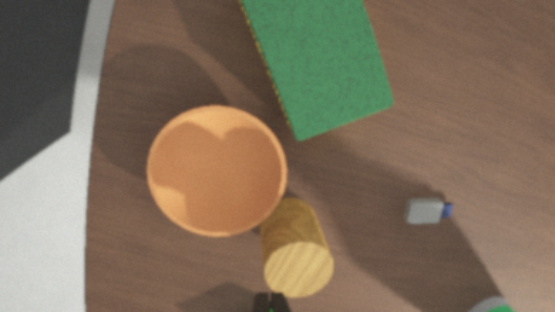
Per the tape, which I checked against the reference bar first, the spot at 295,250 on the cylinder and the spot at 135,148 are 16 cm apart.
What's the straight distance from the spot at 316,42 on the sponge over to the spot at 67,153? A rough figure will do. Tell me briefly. I get 127 cm.
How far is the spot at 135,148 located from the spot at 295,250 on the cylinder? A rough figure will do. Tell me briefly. Using the given value, 16 cm.
